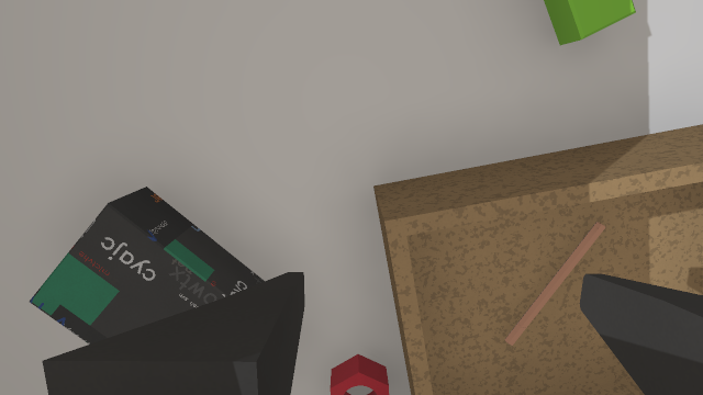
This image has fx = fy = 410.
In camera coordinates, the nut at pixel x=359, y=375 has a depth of 221 millimeters.
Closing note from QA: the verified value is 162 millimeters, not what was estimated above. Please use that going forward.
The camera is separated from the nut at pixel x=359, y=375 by 162 millimeters.
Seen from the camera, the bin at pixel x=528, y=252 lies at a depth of 162 millimeters.
